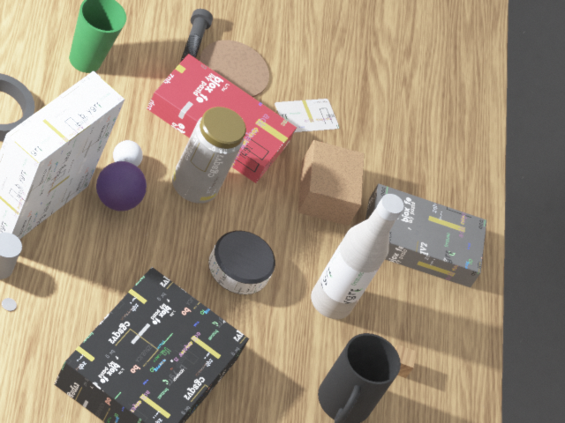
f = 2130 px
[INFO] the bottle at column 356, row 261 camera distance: 9.1 ft
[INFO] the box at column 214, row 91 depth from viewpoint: 9.8 ft
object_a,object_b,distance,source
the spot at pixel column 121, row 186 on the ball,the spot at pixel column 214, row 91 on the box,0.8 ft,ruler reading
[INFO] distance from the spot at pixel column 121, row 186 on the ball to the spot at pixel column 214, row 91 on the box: 0.8 ft
